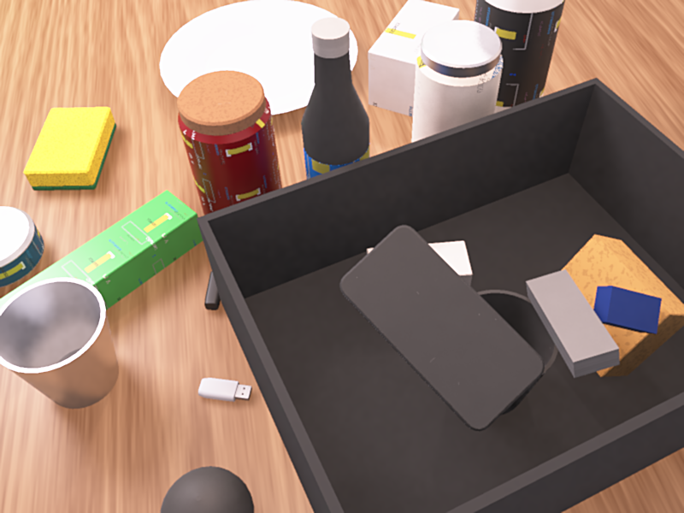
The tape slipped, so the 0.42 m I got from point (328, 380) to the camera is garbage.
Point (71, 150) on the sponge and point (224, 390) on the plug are 0.348 m apart.
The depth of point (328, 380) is 0.593 m.
